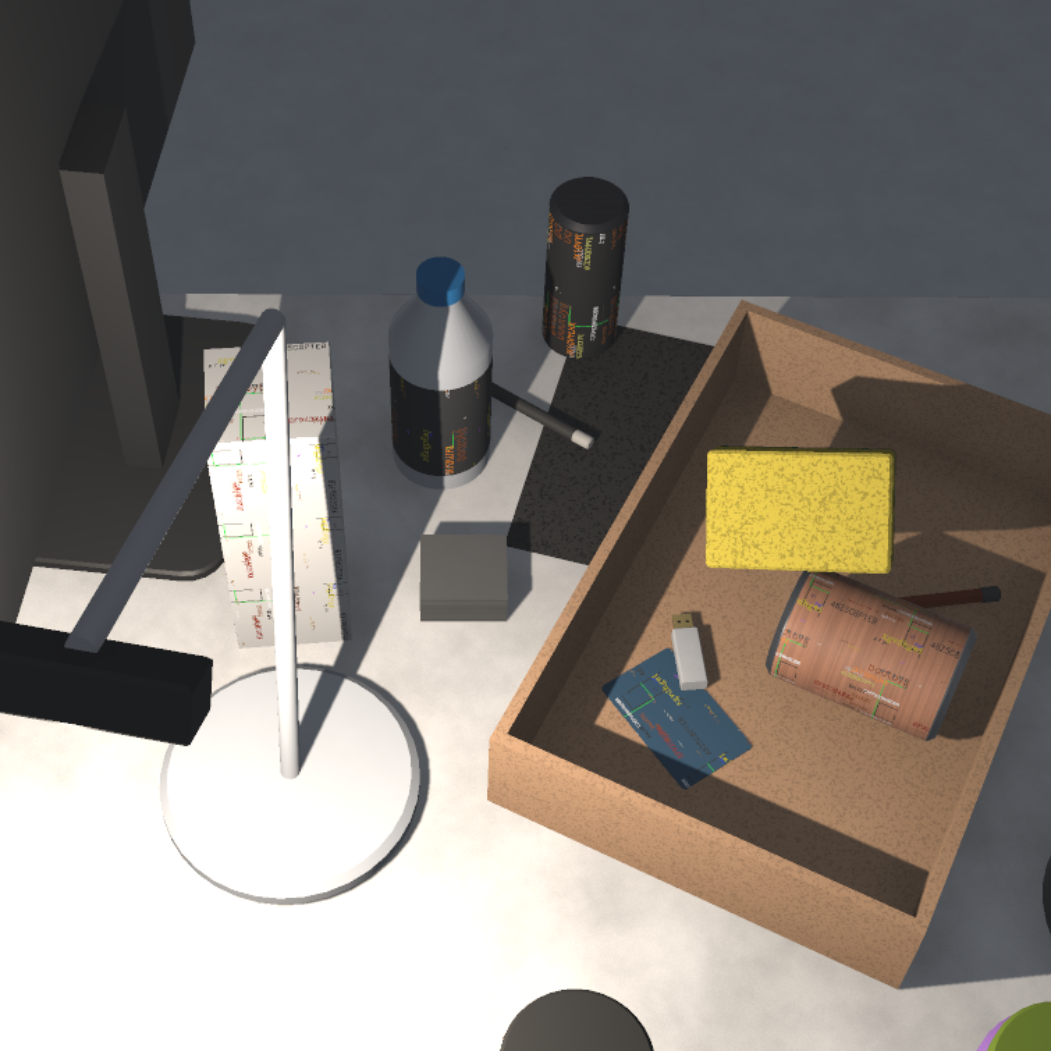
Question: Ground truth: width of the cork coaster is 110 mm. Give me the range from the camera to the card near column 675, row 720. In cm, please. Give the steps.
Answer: True size ≈ 5.3 cm
Edges: (645, 743), (707, 692)
Size in pixels = √((707 - 645)² + (743 - 692)²) = 80 px
Focal length ≈ 1880 px
Depth = focal length · true size / size in pixels = 1880 · 5.3 / 80 = 124.5 cm
